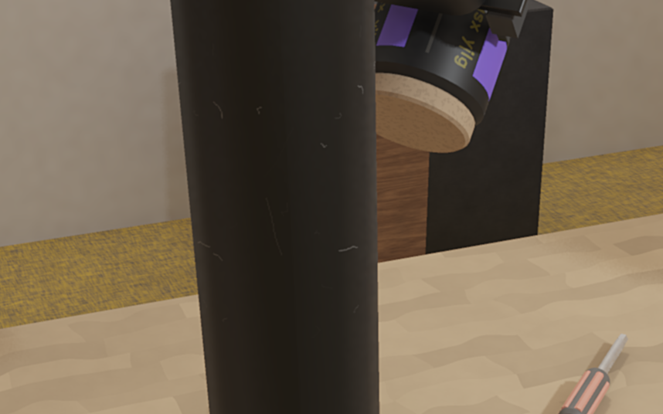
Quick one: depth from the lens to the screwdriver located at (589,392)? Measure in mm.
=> 1148
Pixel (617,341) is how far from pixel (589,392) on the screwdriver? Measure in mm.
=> 109
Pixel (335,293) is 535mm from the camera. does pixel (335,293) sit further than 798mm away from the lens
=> No
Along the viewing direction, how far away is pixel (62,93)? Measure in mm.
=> 3596
